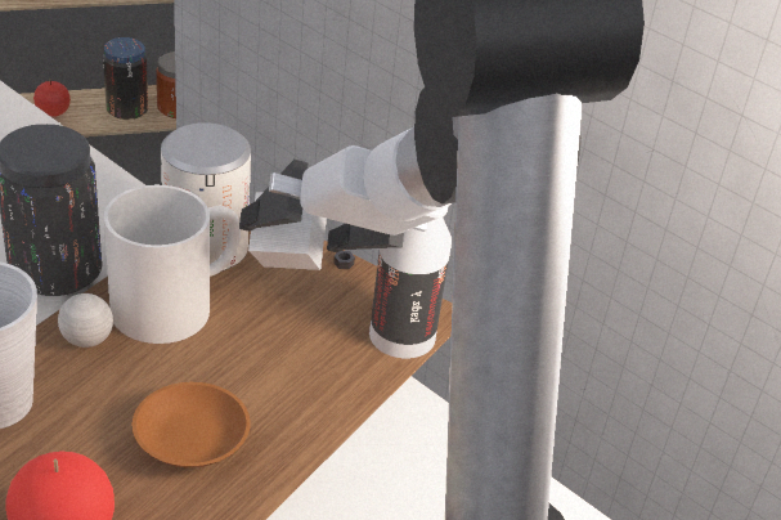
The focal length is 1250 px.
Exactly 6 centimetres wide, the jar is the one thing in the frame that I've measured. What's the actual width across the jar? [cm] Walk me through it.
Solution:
Actual span = 6.0 cm (given)
There's nothing to calculate: the width is 6.0 cm.
